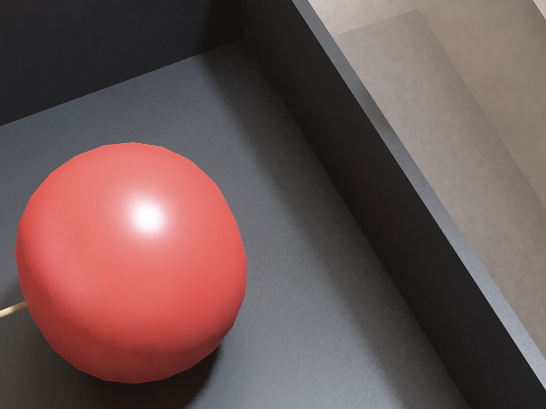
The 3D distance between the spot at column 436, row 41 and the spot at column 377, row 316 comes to 0.14 metres.
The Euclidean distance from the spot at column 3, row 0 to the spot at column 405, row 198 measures 0.17 metres.
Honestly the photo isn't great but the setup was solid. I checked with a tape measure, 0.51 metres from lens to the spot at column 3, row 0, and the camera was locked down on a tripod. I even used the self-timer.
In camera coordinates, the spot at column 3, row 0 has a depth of 0.51 metres.
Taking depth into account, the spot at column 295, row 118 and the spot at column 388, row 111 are 0.04 metres apart.
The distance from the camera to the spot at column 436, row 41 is 0.58 metres.
